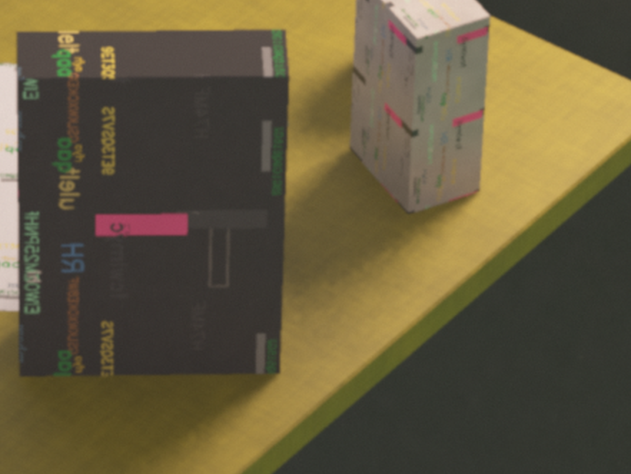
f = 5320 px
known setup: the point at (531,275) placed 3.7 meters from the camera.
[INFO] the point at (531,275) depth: 3.7 meters
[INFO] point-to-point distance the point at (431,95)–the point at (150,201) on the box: 0.23 meters
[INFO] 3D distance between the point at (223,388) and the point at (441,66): 0.24 meters
